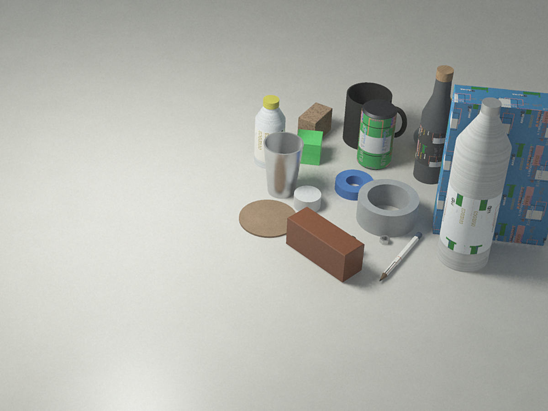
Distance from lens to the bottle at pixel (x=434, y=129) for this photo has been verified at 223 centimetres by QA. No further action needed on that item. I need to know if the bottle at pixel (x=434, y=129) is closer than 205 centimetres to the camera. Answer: no
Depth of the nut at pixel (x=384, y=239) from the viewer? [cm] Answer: 216 centimetres
